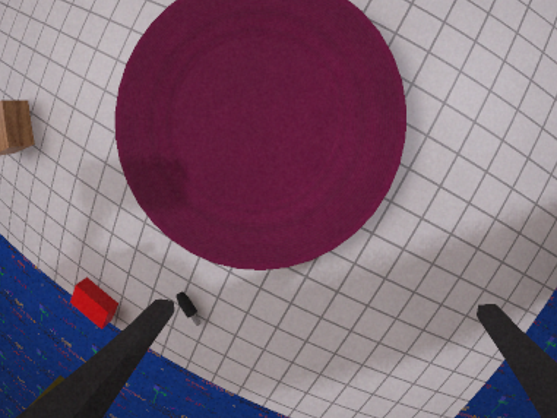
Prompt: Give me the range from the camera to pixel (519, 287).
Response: roughly 244 mm

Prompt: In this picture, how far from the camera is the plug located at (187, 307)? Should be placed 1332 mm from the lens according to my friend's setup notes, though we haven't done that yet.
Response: roughly 283 mm

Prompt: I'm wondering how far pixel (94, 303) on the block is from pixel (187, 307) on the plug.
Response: roughly 94 mm

